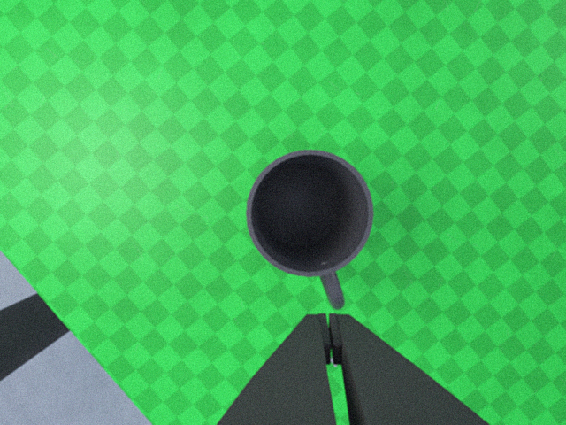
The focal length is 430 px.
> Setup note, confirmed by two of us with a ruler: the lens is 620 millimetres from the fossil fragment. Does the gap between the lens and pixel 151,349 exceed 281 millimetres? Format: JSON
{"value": true}
